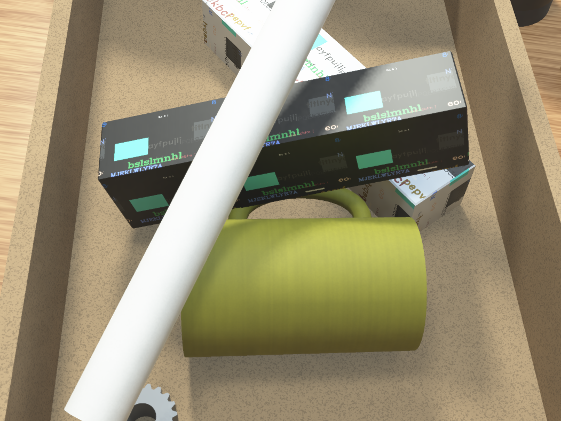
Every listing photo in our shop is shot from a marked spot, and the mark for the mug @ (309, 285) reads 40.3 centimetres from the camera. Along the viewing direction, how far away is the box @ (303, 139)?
42.2 centimetres
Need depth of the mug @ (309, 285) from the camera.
40.3 centimetres
